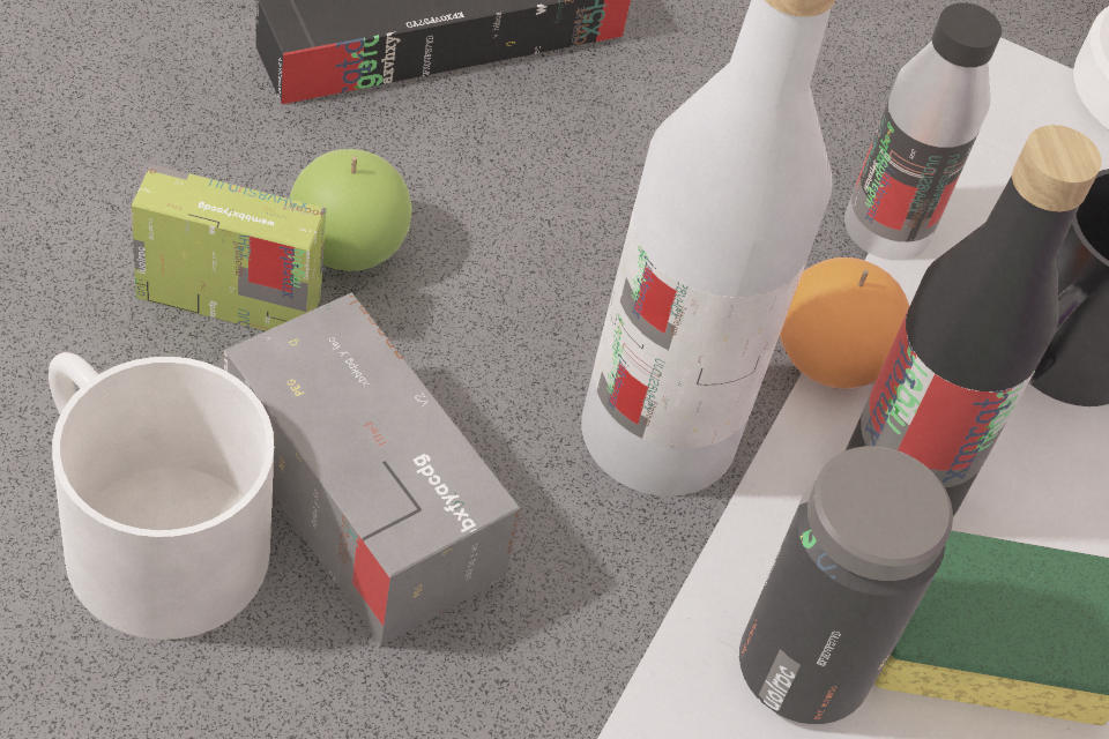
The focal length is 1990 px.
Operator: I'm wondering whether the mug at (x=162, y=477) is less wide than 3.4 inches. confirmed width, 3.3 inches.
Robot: Yes.
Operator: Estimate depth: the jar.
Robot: That's 29.7 inches.
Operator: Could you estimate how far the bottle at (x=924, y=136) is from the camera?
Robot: It's 37.1 inches away.
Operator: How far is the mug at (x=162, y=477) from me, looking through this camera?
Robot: 34.4 inches.
